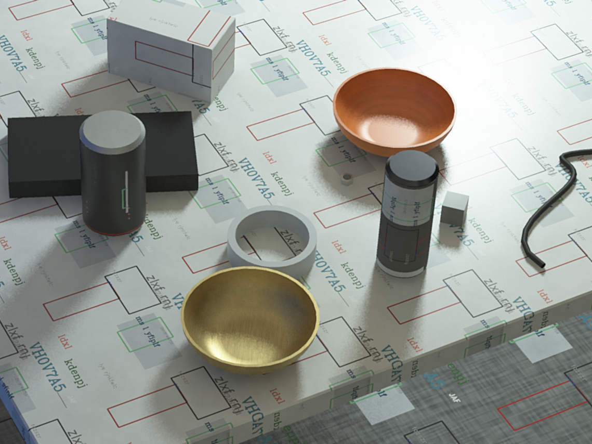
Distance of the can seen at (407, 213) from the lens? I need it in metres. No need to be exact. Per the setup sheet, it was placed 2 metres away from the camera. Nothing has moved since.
2 metres
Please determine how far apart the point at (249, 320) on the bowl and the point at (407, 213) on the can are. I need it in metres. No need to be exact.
0.2 metres
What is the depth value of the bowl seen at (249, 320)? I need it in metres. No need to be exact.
2 metres
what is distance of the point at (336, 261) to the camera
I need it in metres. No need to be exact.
2.1 metres
